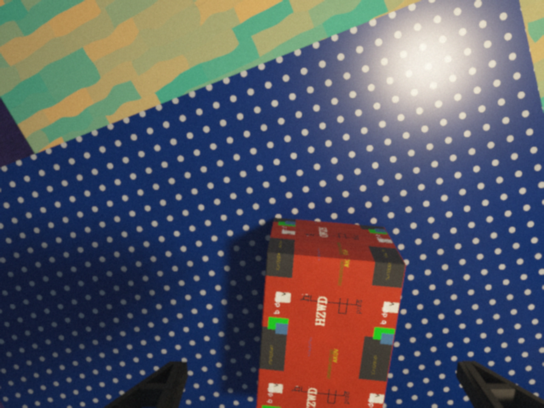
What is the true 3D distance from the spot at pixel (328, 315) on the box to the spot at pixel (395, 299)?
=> approx. 5.3 cm
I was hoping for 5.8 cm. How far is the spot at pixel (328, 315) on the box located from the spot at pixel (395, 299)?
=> approx. 5.3 cm
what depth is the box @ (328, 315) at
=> approx. 33.7 cm
